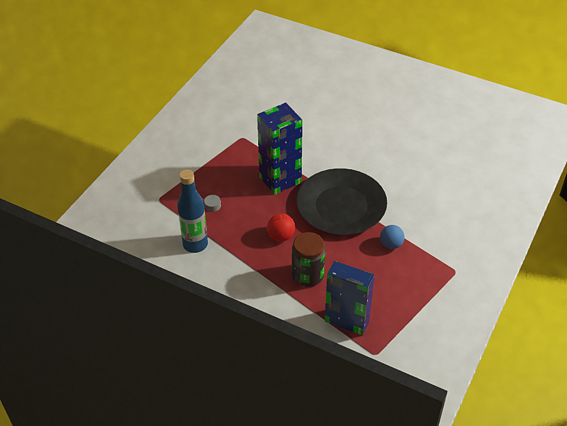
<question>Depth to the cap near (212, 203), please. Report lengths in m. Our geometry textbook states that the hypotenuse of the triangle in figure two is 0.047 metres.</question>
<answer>2.11 metres</answer>
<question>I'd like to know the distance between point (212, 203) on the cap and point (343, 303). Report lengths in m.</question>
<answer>0.47 metres</answer>
